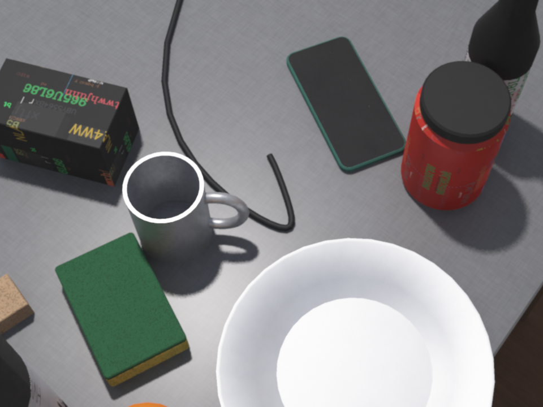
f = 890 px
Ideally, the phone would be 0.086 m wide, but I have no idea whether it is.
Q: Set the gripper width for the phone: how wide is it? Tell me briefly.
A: Probably around 0.073 m.
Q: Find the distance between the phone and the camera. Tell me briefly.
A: 0.896 m from the camera.
